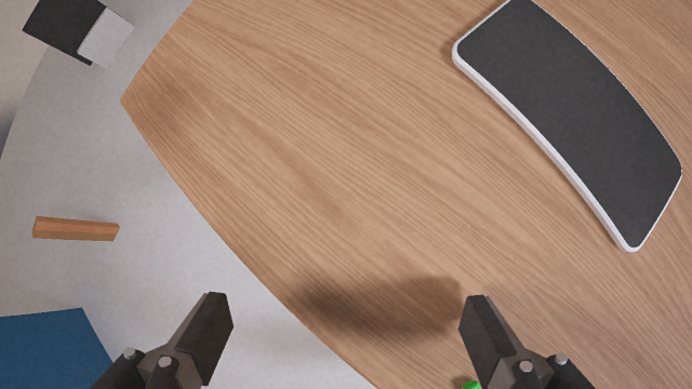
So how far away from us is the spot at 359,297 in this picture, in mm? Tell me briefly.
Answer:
Its depth is about 143 millimeters.
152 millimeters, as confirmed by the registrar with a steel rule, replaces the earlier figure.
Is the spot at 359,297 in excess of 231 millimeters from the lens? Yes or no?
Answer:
No.
